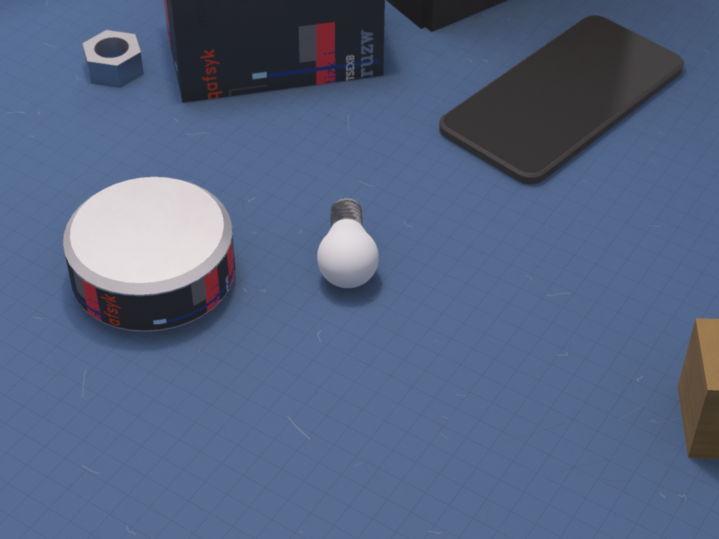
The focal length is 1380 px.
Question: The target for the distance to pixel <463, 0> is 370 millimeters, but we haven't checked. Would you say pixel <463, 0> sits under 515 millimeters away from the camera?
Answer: No

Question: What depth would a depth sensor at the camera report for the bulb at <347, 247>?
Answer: About 692 millimeters

